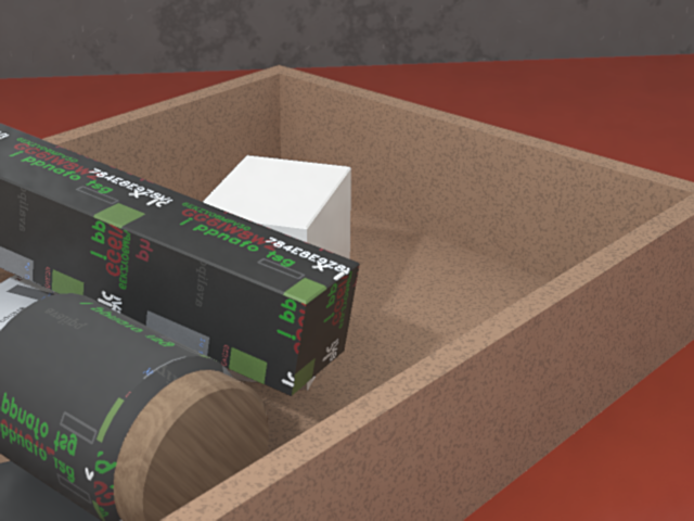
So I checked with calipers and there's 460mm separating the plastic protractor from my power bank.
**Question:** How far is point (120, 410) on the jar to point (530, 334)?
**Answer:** Straight line: 161mm.

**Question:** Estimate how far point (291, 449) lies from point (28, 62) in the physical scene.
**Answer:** I get 664mm.

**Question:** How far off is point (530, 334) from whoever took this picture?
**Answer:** Point (530, 334) sits about 483mm away.

